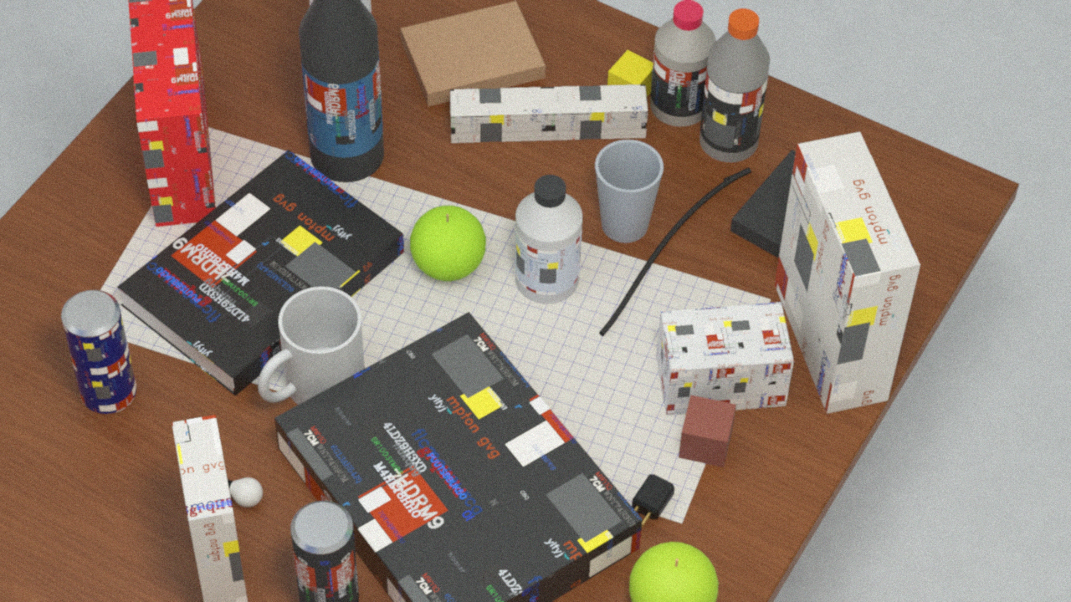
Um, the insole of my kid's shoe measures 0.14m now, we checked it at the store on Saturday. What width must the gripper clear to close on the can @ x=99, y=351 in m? The true width of the can @ x=99, y=351 is 0.05m.
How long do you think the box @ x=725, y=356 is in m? Along its longest axis, the box @ x=725, y=356 measures 0.13m.
